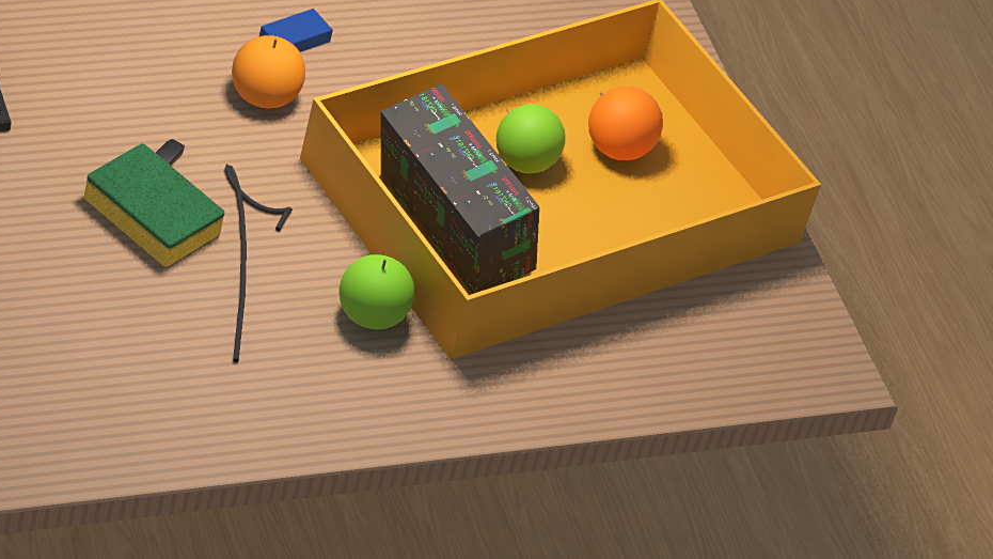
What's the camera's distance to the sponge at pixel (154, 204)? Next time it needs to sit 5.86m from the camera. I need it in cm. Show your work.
Actual size ≈ 11.2 cm
Opposite edges: (106, 164), (202, 245)
Size in the image = sqrt((202 - 106)^2 + (245 - 164)^2) = 126 px
Focal length ≈ 3710 px
Distance from the camera = focal length * actual size / size in the image = 3710 * 11.2 / 126 = 329.8 cm
